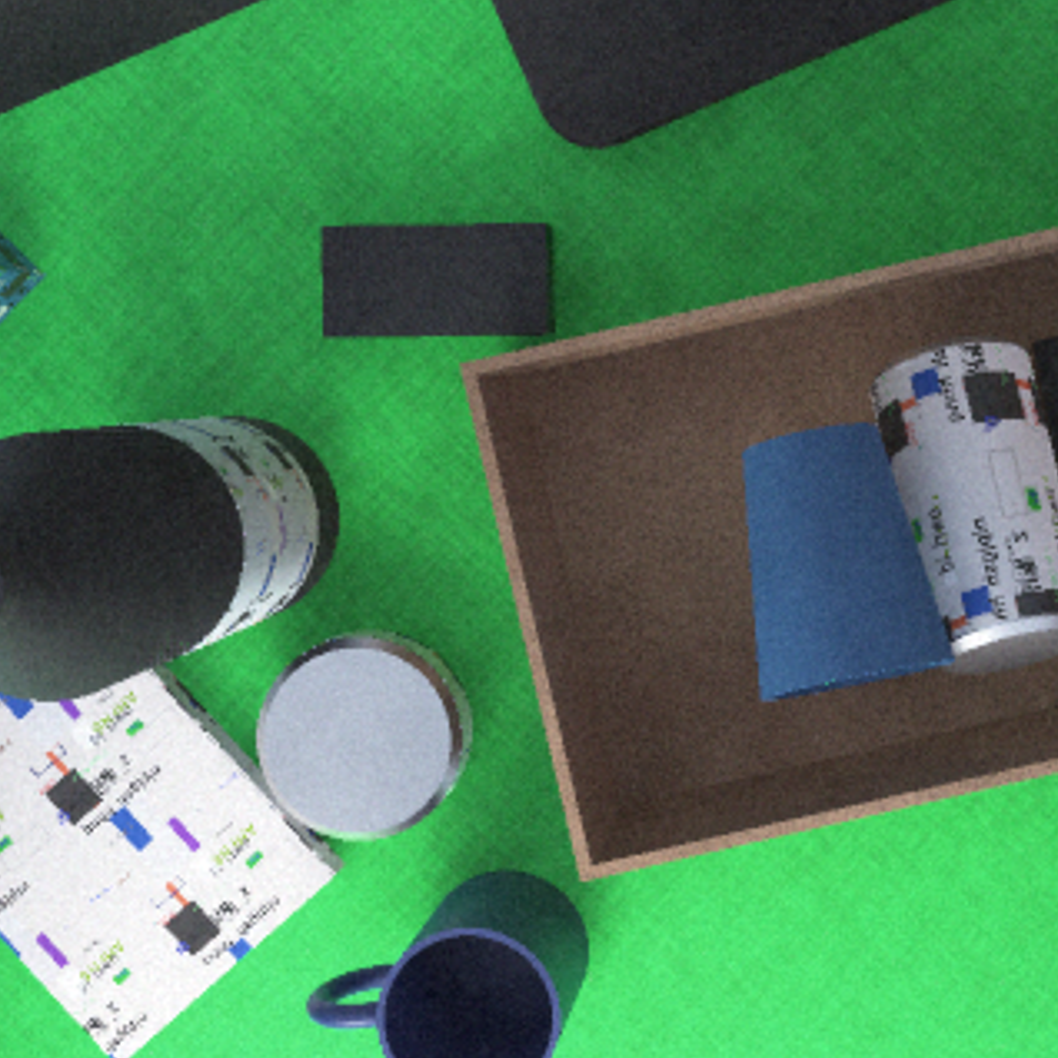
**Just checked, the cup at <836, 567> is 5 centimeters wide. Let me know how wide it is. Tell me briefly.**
It's 5 centimeters.

